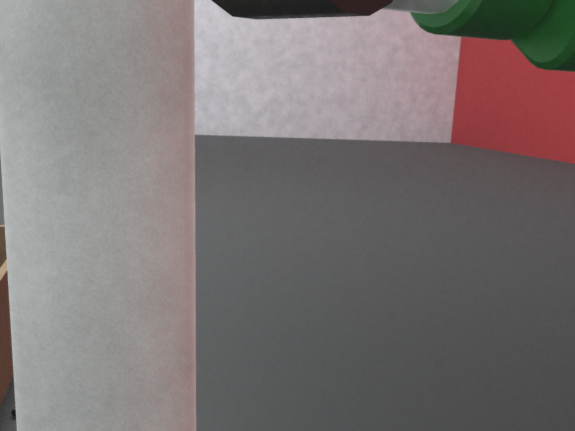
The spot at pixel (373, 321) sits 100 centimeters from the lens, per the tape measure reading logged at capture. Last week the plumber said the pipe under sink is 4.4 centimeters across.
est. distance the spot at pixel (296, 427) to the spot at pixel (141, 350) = 53 centimeters
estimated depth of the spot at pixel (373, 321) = 100 centimeters
